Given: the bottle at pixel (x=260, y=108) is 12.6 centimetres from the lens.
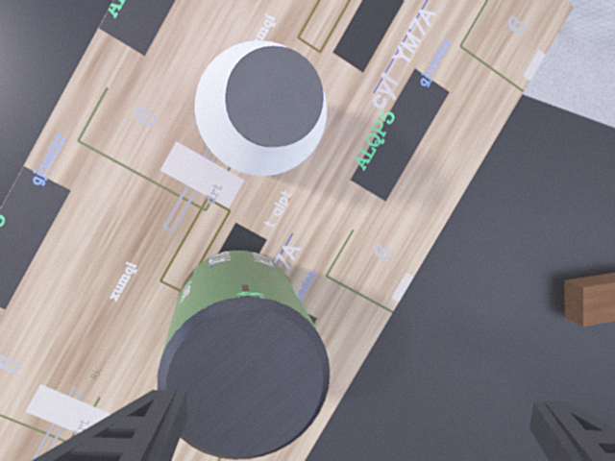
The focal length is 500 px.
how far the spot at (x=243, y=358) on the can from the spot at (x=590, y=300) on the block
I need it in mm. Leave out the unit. 215
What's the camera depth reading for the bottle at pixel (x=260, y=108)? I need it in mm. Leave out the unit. 126
